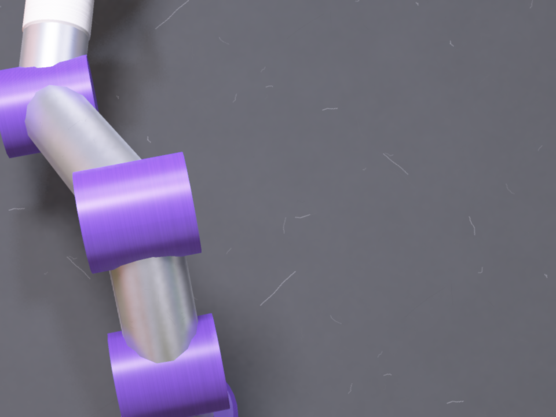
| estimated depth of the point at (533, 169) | 145 cm |
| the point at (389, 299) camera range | 139.3 cm |
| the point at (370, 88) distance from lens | 149.1 cm |
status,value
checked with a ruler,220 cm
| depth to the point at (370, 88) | 220 cm |
